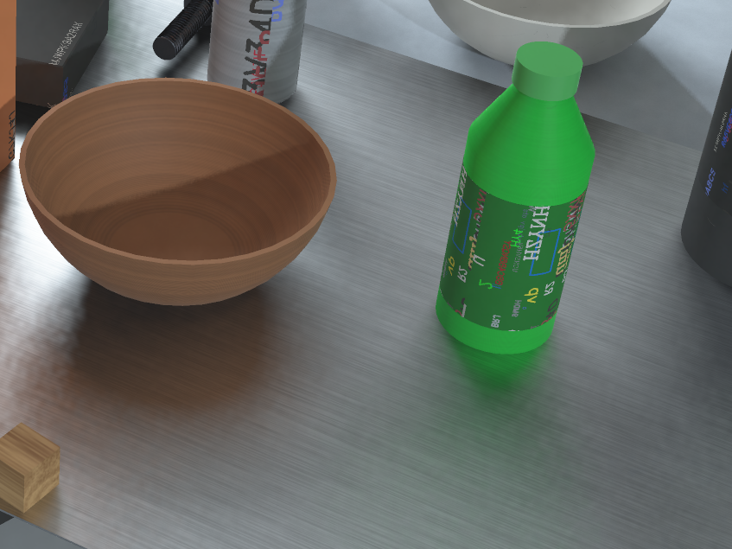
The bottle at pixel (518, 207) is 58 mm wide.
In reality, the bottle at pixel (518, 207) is 58 mm wide.
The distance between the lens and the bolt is 1055 mm.
